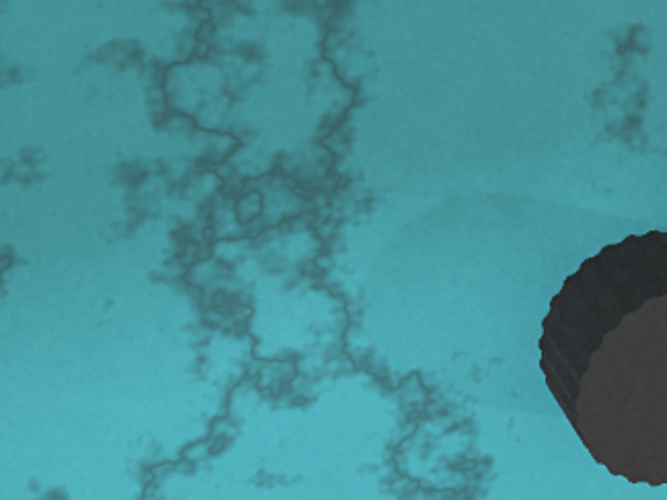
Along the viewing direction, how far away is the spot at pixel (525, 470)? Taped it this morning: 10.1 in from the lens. 10.1 in
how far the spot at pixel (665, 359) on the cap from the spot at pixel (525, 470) 1.5 in
